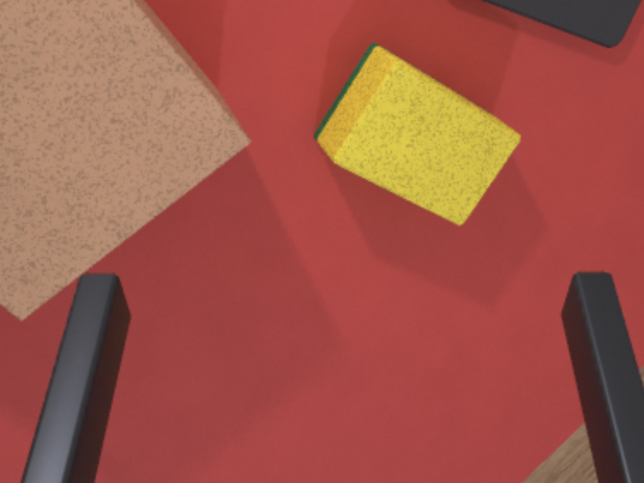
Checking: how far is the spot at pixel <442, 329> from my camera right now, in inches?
Approx. 23.7 inches.
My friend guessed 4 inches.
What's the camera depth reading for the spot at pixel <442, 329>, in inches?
Approx. 23.7 inches.
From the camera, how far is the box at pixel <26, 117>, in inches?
Approx. 14 inches.
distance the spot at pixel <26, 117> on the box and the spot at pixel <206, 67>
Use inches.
Approx. 4.7 inches.
